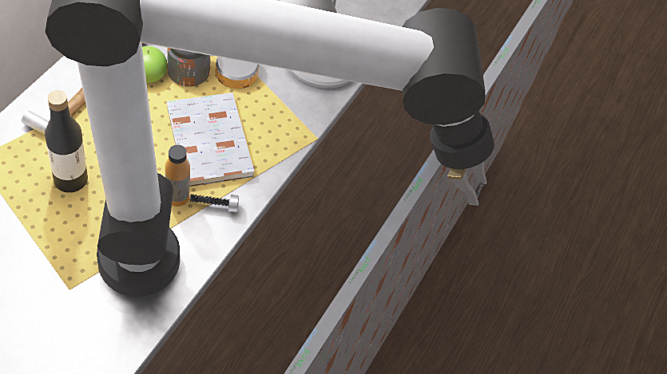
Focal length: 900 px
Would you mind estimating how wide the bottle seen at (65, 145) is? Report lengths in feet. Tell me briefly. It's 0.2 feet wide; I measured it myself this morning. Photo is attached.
0.2 feet, as you mentioned.
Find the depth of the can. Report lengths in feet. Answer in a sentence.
The camera is 6.2 feet from the can.
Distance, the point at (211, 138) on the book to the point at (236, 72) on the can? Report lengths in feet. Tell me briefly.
0.5 feet
